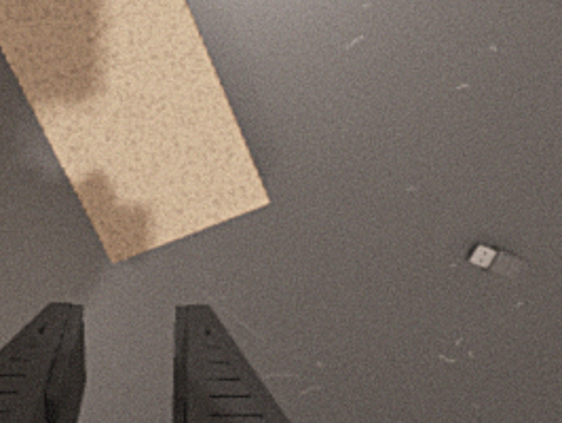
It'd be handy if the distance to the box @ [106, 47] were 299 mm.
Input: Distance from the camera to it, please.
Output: It's about 304 mm away.
